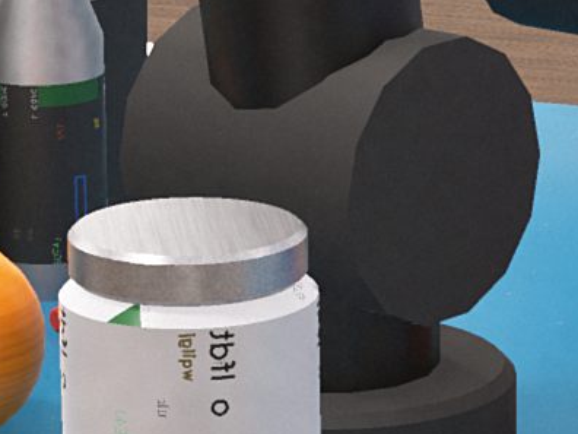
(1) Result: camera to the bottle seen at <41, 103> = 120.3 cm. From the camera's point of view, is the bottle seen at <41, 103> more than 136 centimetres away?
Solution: No
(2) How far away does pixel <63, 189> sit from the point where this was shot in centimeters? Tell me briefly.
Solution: Relative to the camera, pixel <63, 189> sits at a depth of 121.1 centimetres.
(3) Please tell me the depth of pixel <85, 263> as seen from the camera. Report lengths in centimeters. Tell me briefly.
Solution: The distance between the lens and pixel <85, 263> is 90.4 centimetres.
